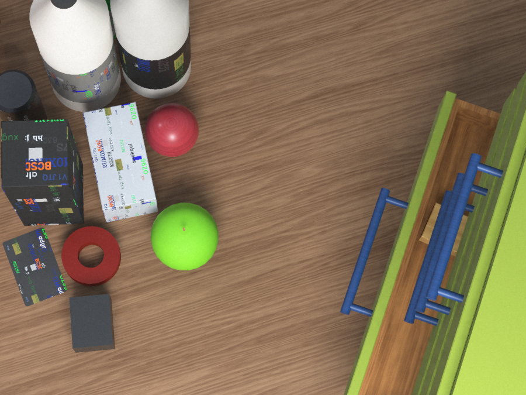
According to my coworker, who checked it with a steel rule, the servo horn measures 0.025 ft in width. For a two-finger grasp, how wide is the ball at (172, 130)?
0.2 ft

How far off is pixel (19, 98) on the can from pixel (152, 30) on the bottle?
0.7 ft

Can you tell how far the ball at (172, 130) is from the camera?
5.9 ft

